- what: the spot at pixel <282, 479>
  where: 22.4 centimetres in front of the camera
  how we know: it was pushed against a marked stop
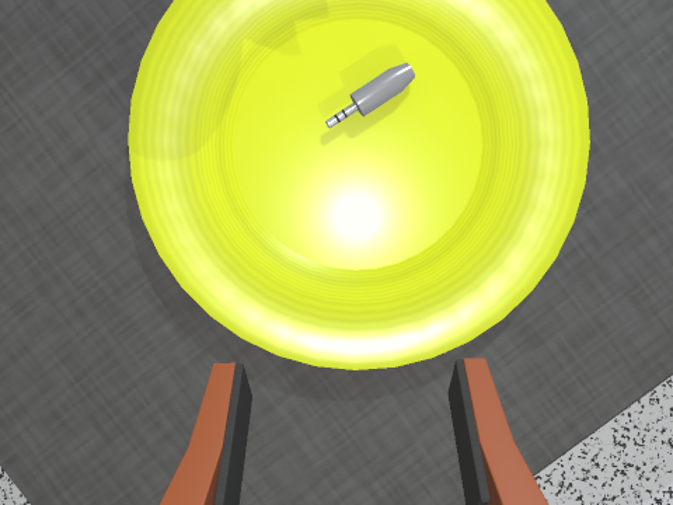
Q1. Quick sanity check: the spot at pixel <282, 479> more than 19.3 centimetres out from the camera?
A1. Yes

